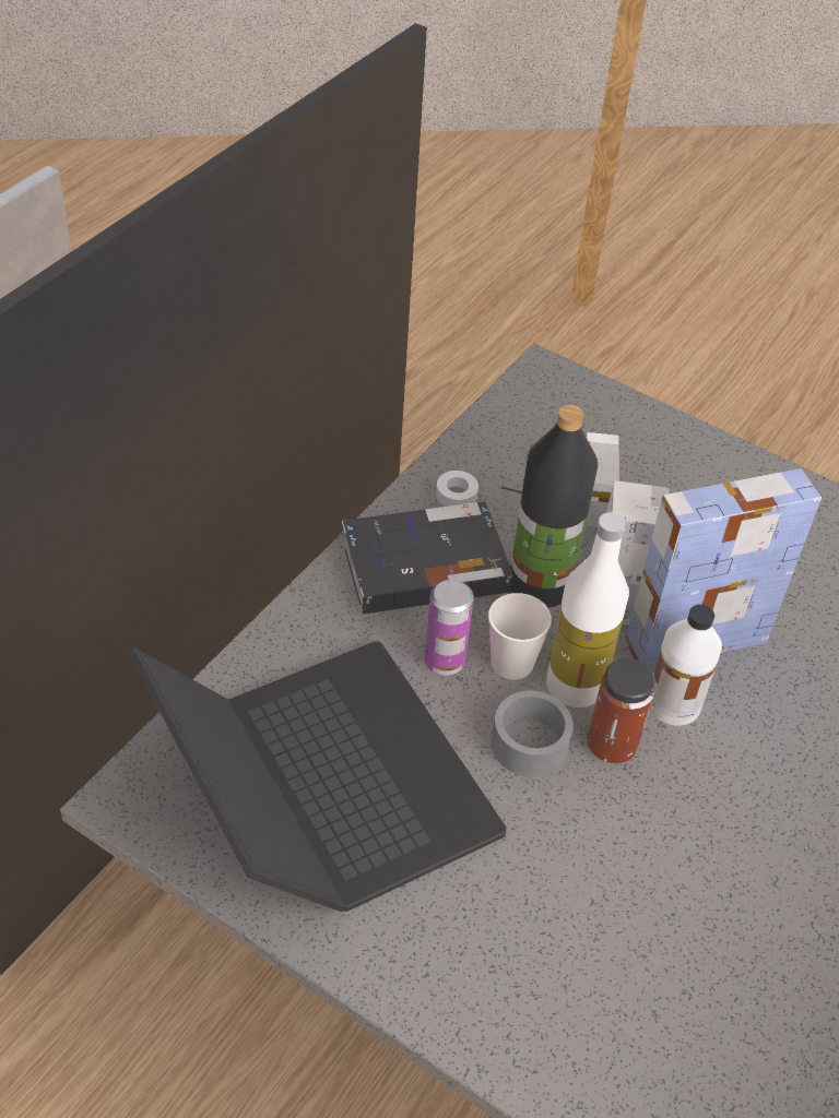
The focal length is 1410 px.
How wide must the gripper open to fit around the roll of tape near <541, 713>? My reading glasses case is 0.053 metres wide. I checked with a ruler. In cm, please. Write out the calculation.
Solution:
Distance from the camera ~ 169.4 cm
Opposite edges: (494, 725), (569, 742)
Span in the image = sqrt((569 - 494)**2 + (742 - 725)**2) = 77 px
Real span = distance from the camera * span in the image / focal length = 169.4 * 77 / 1410 = 9.3 cm
